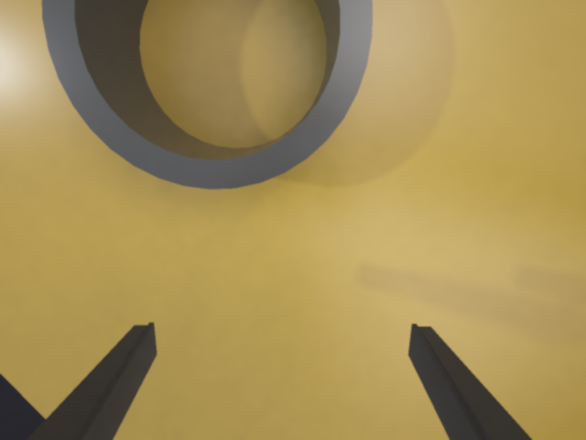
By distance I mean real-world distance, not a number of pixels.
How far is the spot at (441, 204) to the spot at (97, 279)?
16.3 centimeters
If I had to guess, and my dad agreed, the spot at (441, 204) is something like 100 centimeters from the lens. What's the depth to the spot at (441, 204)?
17.3 centimeters
